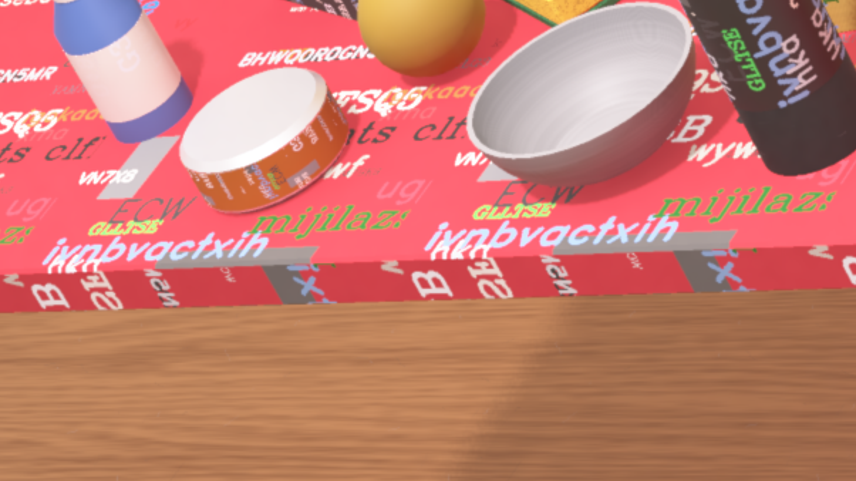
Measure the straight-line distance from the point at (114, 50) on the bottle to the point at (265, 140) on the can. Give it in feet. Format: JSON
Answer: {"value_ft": 0.5}
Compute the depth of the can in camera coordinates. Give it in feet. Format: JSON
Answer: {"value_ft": 8.8}
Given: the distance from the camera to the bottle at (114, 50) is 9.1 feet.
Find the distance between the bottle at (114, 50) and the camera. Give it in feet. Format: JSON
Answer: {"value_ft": 9.1}
